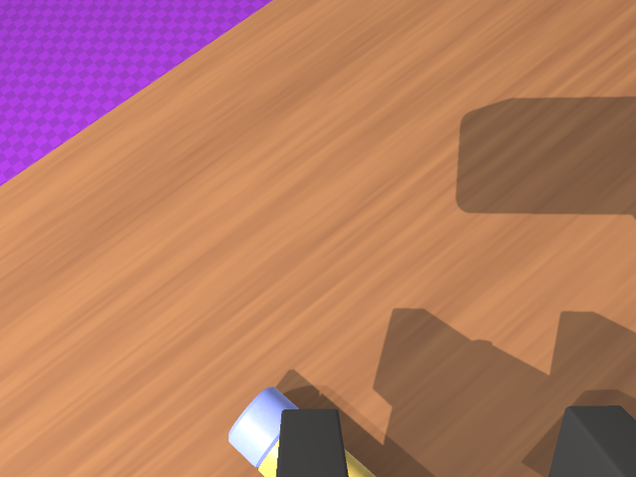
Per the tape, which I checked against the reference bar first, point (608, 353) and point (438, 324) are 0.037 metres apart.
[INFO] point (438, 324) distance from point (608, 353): 0.037 metres
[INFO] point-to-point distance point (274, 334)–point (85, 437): 0.05 metres
